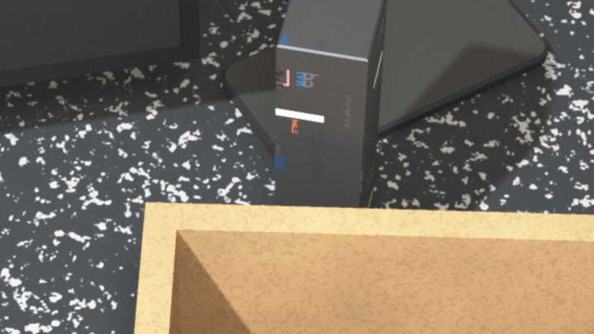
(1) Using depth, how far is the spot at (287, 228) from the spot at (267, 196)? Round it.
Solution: 16 centimetres.
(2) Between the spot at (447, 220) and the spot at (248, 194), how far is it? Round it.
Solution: 18 centimetres.
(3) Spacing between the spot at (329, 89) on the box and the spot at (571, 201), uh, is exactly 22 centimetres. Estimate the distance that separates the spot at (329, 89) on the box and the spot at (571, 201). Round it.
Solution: 22 centimetres.
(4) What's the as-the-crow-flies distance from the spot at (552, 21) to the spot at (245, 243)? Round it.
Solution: 30 centimetres.
